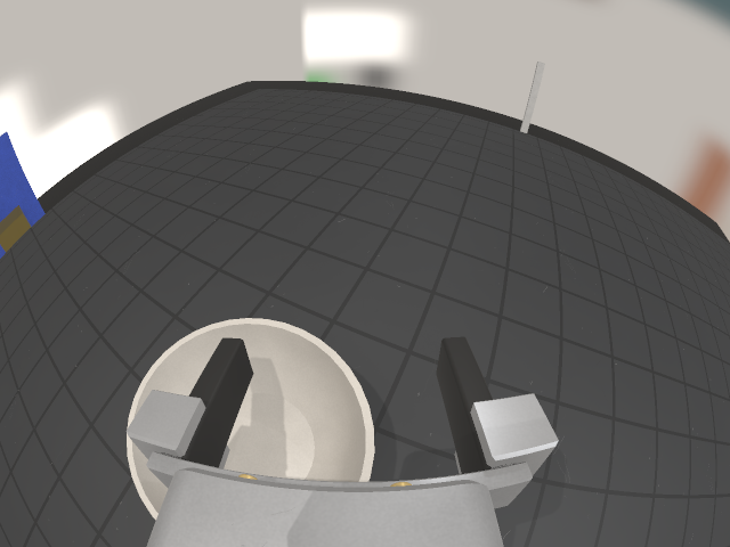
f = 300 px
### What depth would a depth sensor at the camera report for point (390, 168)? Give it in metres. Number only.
0.288

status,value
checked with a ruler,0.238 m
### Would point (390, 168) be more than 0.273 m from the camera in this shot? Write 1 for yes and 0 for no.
0

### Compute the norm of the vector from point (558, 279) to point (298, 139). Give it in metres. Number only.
0.264

